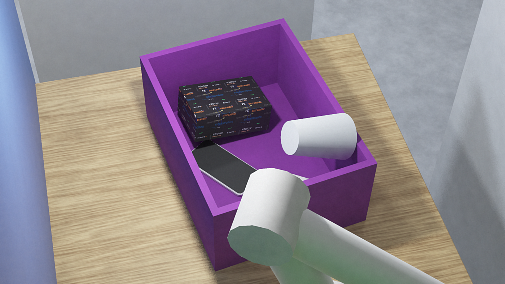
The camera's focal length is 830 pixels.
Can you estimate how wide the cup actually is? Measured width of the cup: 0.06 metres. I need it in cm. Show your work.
True size: about 6.0 cm (from the question)
There's nothing to calculate: the width is 6.0 cm.
